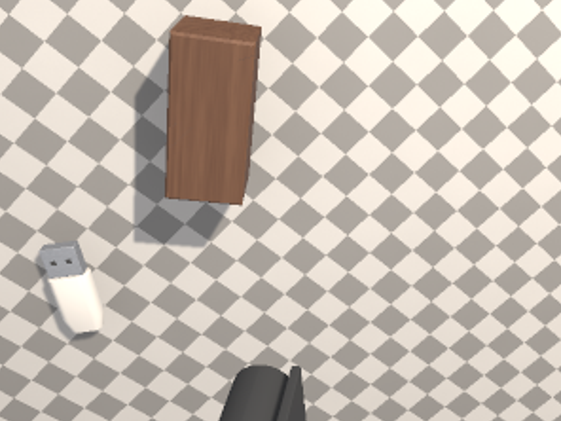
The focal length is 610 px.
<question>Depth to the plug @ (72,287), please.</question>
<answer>24 cm</answer>
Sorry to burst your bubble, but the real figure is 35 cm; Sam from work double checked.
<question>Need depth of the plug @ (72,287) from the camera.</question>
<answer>35 cm</answer>
